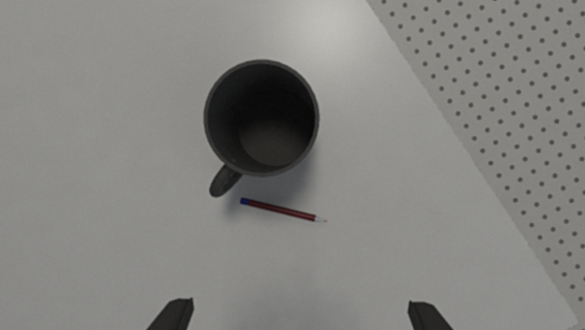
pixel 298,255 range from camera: 37.1 centimetres
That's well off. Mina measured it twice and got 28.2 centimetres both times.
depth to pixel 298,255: 28.2 centimetres
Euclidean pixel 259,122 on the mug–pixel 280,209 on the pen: 7 centimetres
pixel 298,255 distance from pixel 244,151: 9.2 centimetres
